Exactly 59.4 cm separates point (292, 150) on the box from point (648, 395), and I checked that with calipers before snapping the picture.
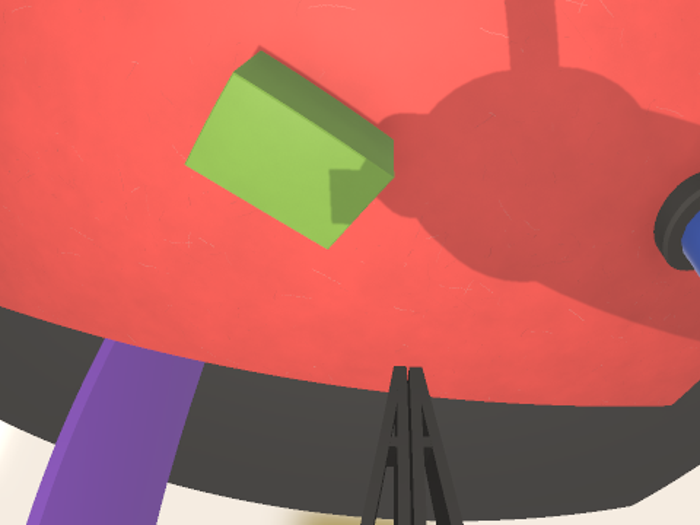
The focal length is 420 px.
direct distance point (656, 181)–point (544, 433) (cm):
296
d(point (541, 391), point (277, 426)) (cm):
258.5
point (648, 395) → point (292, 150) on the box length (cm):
59.4
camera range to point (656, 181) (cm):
26.7
